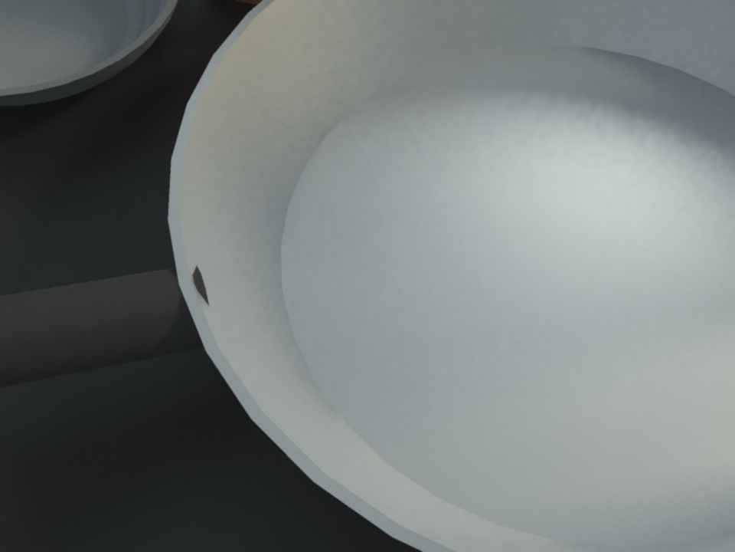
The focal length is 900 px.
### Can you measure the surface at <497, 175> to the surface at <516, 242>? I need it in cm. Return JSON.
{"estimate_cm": 2.7}

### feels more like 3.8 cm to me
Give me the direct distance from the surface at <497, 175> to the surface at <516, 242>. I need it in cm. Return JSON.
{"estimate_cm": 2.7}

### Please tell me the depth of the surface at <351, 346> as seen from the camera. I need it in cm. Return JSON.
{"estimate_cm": 26.2}

